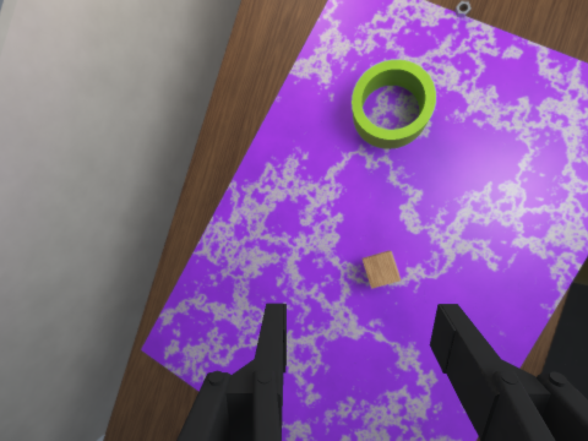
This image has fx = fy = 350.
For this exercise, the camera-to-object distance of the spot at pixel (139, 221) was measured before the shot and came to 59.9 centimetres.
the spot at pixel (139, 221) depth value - 59.9 centimetres
